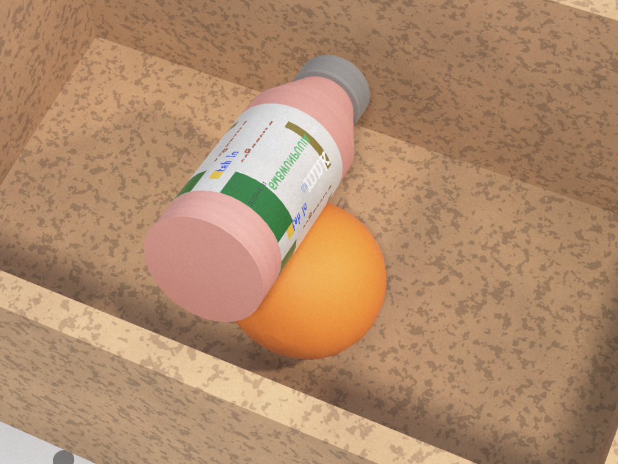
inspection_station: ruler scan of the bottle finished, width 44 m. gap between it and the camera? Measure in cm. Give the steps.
44 m can't be right, so I'll go by the picture.
Real size: about 4.4 cm
Endpoints: (213, 149), (316, 219)
Size in pixels = sqrt((316 - 213)^2 + (219 - 149)^2) = 125 px
Focal length: about 1410 px
Depth = focal length * real size / size in pixels = 1410 * 4.4 / 125 = 49.6 cm
